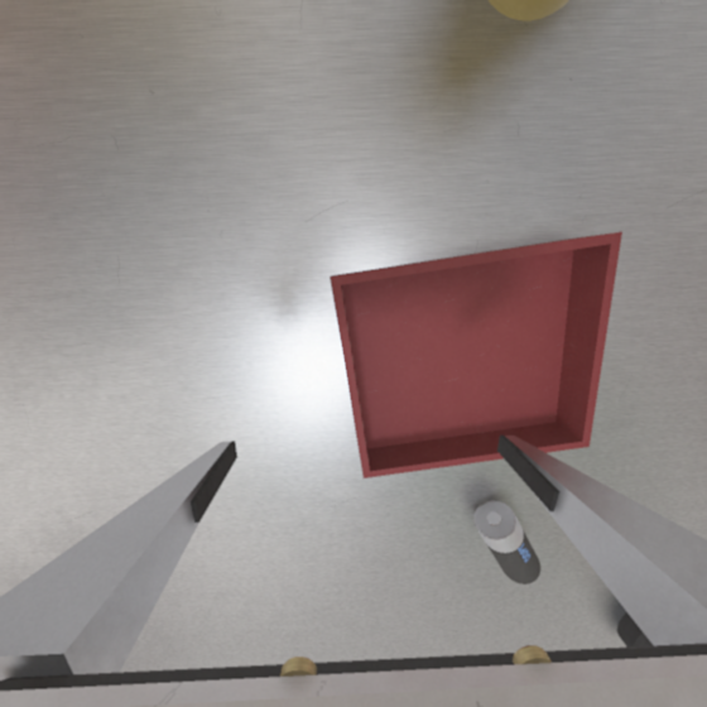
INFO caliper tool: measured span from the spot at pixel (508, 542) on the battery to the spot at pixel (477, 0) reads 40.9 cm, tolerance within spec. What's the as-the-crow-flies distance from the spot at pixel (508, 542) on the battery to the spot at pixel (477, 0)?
40.9 cm
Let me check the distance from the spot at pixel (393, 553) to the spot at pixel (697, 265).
Around 39.2 cm
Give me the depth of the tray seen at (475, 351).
Around 22.9 cm
